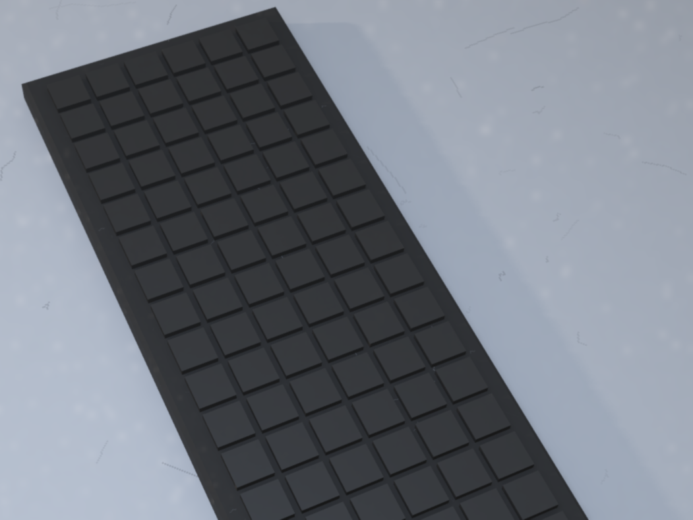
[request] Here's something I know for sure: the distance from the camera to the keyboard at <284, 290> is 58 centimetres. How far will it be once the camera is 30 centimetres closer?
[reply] 28 centimetres
